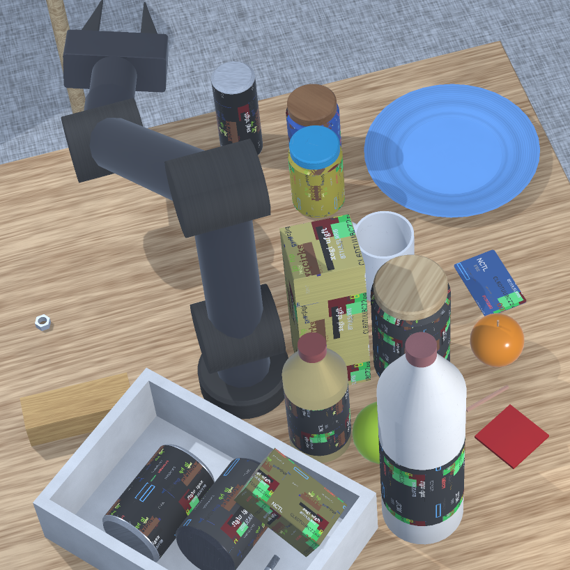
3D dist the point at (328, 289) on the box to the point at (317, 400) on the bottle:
0.12 meters.
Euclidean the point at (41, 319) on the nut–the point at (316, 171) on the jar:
0.37 meters.
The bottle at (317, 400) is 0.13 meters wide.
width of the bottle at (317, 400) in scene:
0.13 meters.
